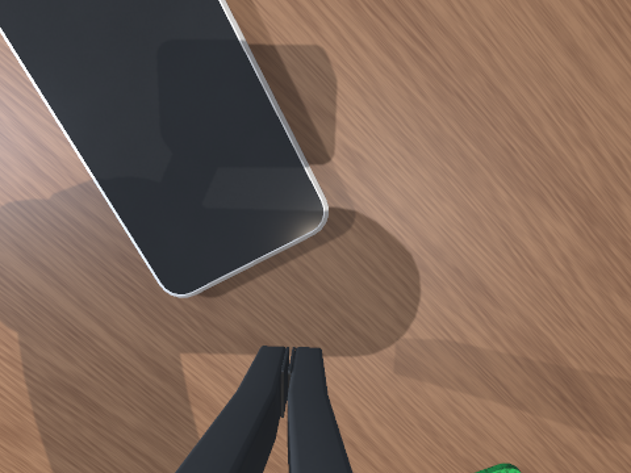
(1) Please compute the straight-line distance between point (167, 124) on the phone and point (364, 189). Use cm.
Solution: 7.8 cm
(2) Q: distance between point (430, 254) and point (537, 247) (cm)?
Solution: 4.4 cm
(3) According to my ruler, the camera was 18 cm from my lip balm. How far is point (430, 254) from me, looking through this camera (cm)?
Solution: 13.9 cm
